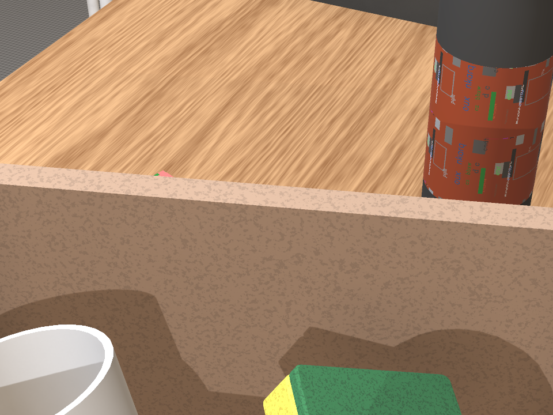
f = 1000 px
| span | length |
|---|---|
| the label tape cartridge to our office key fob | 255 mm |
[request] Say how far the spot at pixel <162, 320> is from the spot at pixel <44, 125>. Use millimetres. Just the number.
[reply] 444
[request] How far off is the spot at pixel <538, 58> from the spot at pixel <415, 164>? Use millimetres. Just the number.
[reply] 194
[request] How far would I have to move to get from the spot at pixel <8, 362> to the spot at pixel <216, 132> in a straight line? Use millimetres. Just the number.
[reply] 464
